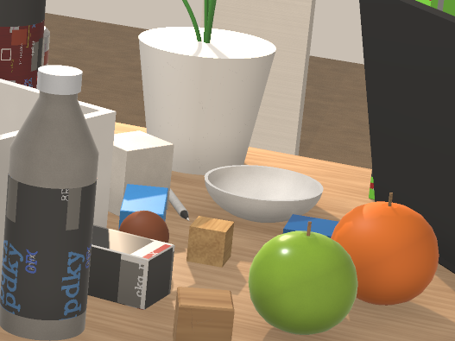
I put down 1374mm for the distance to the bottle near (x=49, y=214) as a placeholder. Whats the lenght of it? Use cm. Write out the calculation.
Depth ≈ 120.0 cm
Endpoints: (39, 339), (60, 65)
Span in pixels = √((60 − 39)² + (339 − 65)²) = 275 px
Focal length ≈ 1770 px
Real span = depth × span in pixels ÷ focal length = 120.0 × 275 ÷ 1770 = 18.6 cm
